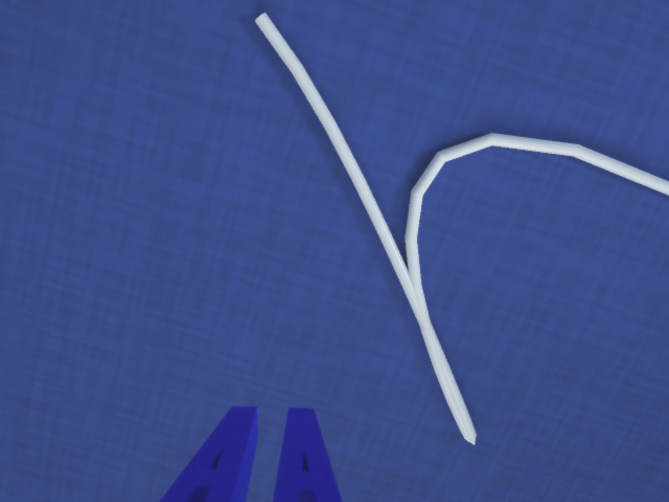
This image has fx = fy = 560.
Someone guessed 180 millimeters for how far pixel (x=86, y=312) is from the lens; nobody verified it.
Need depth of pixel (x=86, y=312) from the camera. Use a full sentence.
The camera is separated from pixel (x=86, y=312) by 235 millimeters.
